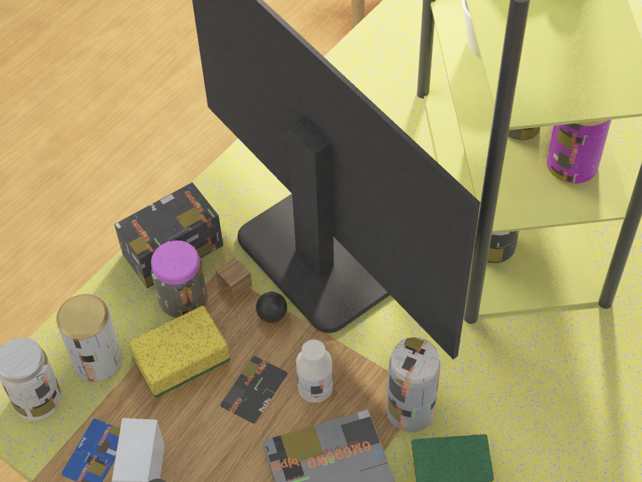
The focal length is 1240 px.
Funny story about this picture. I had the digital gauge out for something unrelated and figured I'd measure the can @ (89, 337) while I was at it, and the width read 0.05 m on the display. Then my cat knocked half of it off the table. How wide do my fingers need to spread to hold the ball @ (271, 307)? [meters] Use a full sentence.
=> Edge to edge, the ball @ (271, 307) spans 0.03 m.
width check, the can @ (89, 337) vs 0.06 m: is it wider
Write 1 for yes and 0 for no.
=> 0
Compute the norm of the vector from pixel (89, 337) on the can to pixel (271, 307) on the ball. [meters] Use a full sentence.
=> Between pixel (89, 337) on the can and pixel (271, 307) on the ball, the distance is 0.19 m.
